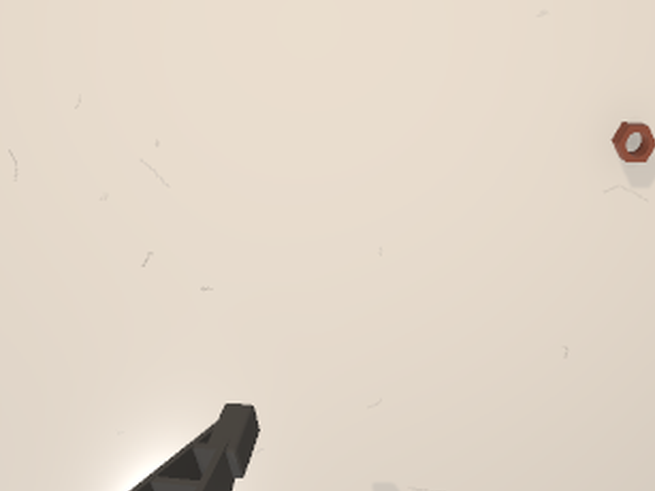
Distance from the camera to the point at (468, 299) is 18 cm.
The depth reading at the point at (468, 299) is 18 cm.
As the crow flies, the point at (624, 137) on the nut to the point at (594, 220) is 3.1 cm.
